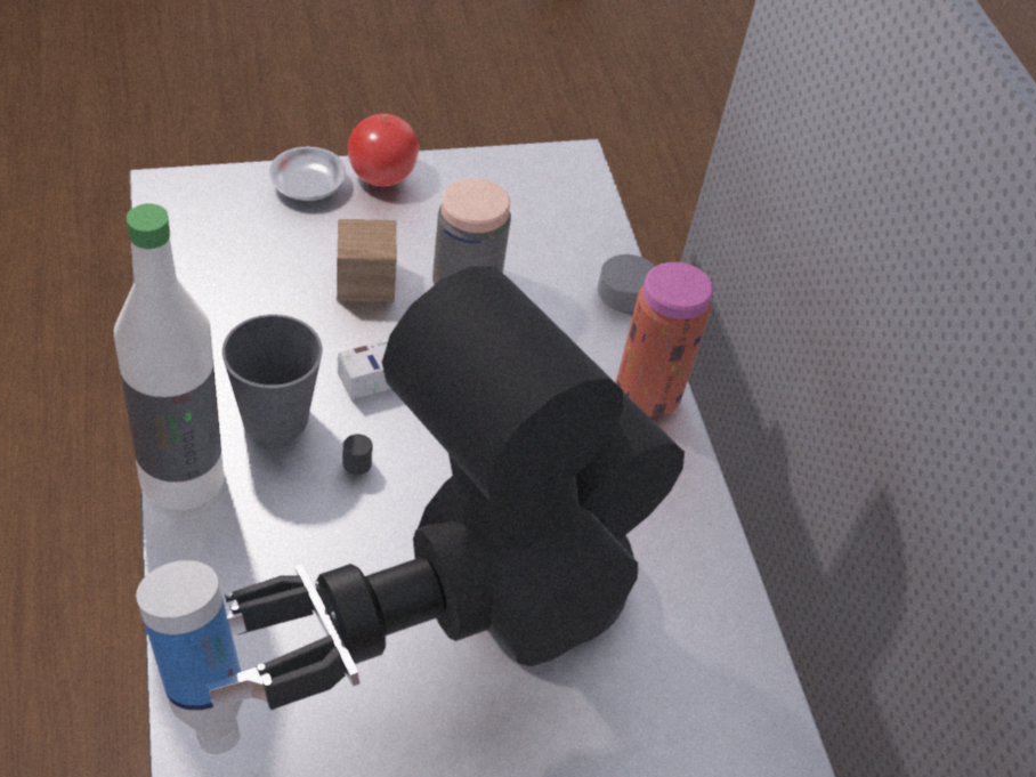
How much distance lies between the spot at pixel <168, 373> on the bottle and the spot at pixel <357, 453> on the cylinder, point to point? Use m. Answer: Roughly 0.216 metres.
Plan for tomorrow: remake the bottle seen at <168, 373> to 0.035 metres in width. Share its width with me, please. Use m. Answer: Roughly 0.072 metres.
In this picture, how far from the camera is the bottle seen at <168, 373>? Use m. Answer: Roughly 1.026 metres.
